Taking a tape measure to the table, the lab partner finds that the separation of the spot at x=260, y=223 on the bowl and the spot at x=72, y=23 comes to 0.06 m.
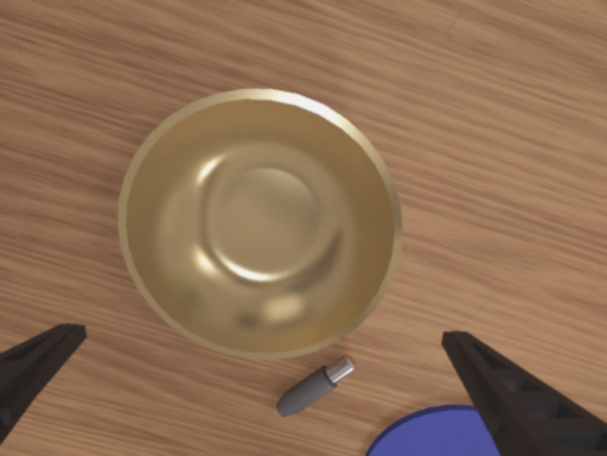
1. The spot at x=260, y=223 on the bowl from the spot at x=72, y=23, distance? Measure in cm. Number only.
6
